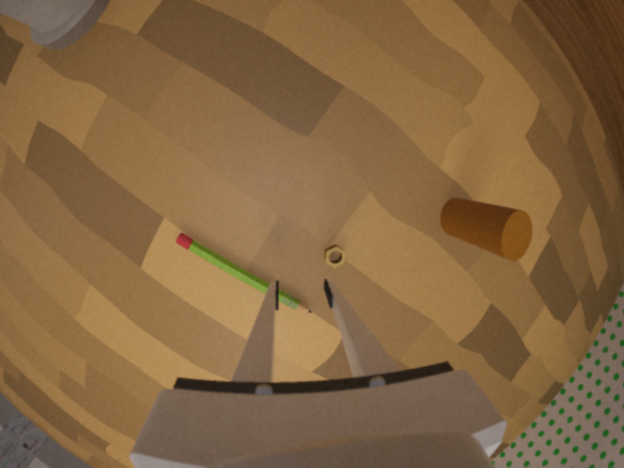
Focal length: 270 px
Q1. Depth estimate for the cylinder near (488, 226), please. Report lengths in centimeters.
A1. 13.5 centimetres, roughly.

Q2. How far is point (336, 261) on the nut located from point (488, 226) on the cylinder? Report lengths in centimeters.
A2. 10.1 centimetres or so.

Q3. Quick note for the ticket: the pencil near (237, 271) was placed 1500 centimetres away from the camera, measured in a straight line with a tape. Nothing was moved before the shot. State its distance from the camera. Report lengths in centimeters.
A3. 1500 centimetres can't be right. It looks like about 17.1 centimetres.

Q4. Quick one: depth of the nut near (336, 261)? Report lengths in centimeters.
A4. 18.2 centimetres or so.

